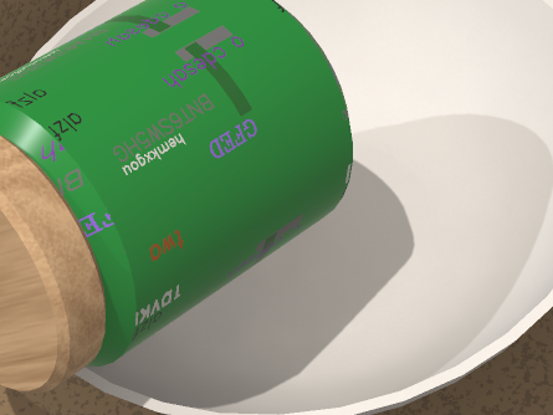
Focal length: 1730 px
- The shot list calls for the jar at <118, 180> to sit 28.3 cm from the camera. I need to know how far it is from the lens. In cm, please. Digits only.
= 39
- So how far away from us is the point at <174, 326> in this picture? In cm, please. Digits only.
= 48.5
